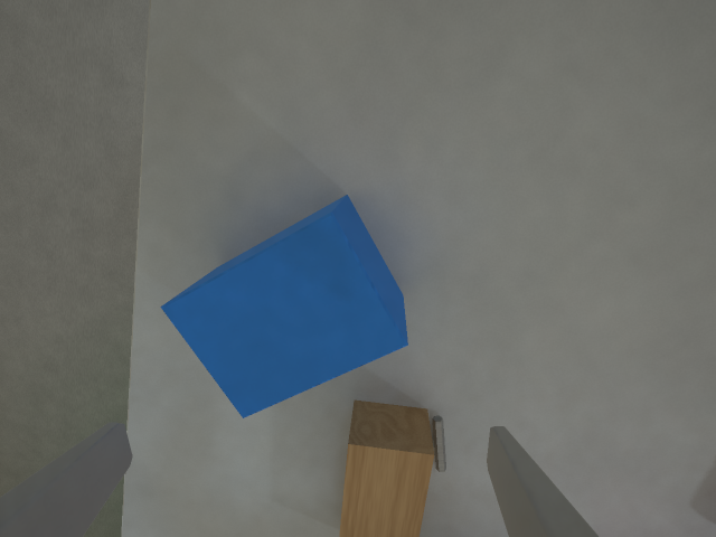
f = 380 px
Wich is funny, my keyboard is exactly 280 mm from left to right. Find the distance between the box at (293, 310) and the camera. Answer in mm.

Around 128 mm.

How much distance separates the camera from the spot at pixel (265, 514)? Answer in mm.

Around 224 mm.

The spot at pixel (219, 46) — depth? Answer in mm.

Around 149 mm.

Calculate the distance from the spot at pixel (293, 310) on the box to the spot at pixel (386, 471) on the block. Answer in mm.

Around 94 mm.

